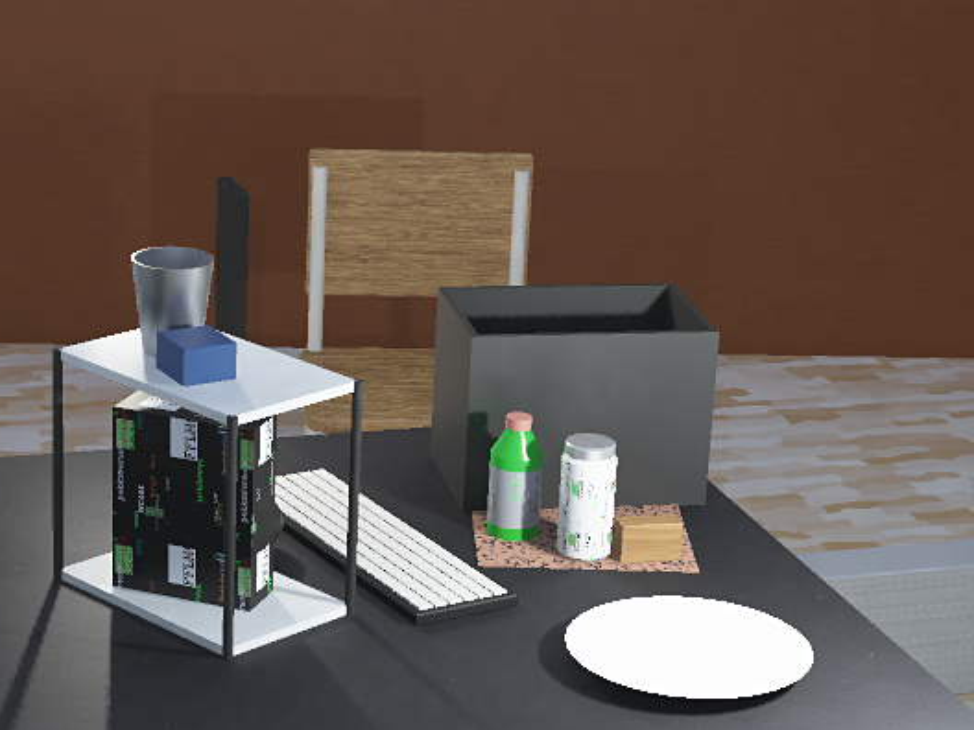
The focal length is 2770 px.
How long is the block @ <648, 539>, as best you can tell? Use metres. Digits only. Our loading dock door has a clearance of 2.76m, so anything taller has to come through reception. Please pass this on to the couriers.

0.08

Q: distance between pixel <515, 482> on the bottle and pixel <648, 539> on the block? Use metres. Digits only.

0.17

